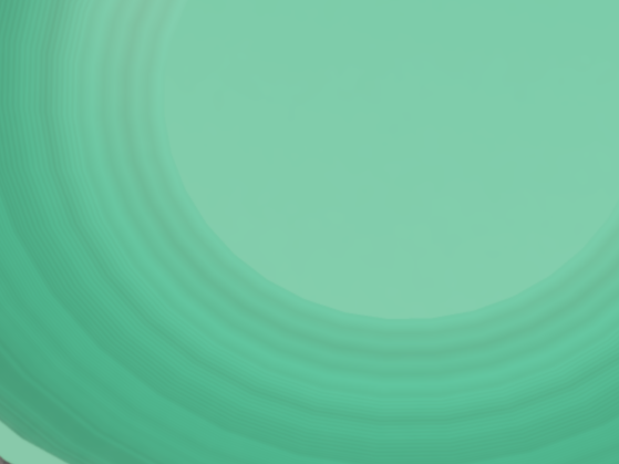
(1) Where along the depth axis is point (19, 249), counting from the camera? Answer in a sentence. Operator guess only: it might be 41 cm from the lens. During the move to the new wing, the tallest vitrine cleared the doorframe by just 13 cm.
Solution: Point (19, 249) sits 38 cm from the camera.
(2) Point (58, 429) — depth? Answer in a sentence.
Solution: The distance from the camera to point (58, 429) is 35 cm.
